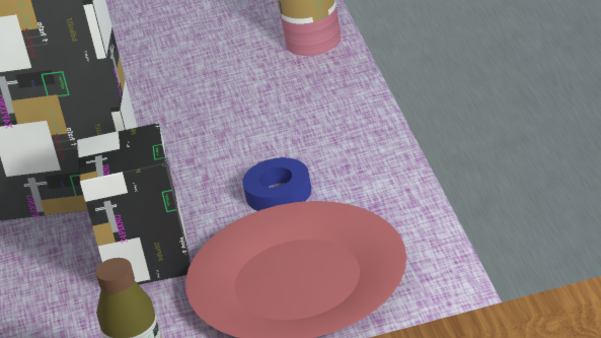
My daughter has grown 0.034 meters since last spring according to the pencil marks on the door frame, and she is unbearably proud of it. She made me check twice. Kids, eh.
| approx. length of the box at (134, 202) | 0.14 meters |
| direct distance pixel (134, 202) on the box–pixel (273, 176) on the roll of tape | 0.19 meters |
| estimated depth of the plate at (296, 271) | 1.7 meters |
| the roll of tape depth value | 1.81 meters |
